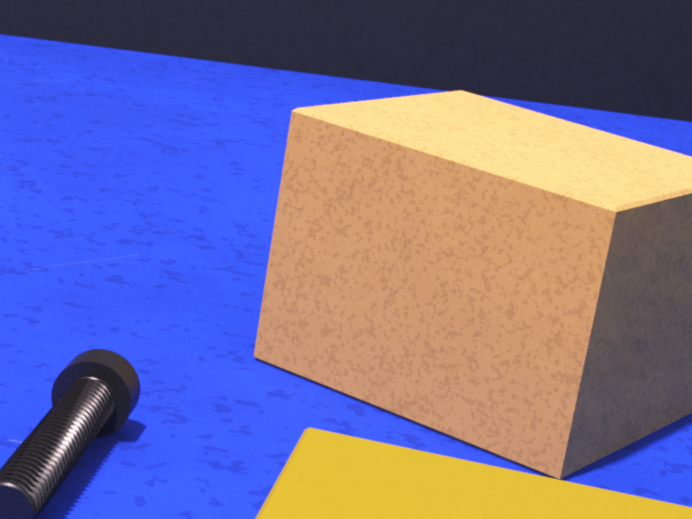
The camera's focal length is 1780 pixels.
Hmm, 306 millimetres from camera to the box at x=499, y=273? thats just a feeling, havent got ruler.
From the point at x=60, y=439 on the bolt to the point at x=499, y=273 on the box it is 99 millimetres.
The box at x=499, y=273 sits 363 millimetres from the camera.
